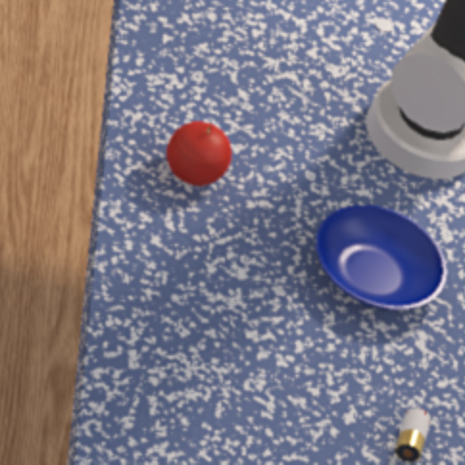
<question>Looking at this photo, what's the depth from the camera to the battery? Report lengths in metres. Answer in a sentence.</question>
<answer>In camera coordinates, the battery has a depth of 4.2 m.</answer>
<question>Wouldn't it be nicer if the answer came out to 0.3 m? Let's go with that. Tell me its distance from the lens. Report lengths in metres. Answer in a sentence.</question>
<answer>Measured from the camera, the battery is 4.2 m away.</answer>
